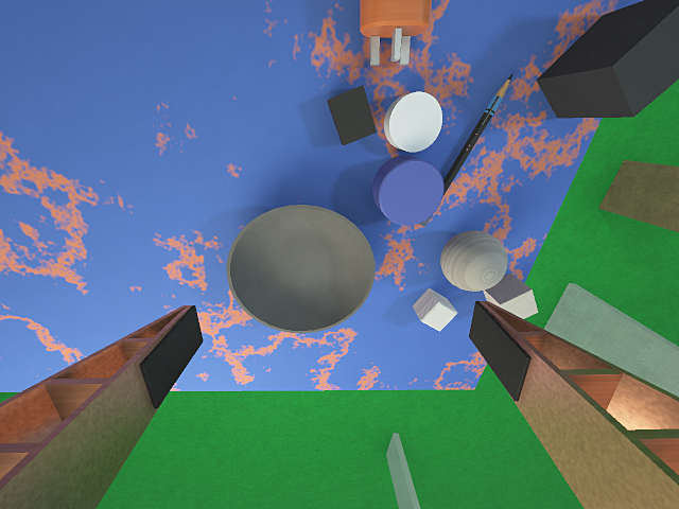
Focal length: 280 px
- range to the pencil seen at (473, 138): 0.232 metres
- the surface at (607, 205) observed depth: 1.301 metres
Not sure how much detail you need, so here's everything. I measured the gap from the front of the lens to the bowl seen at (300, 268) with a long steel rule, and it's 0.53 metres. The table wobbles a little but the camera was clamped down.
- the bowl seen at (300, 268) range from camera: 0.53 metres
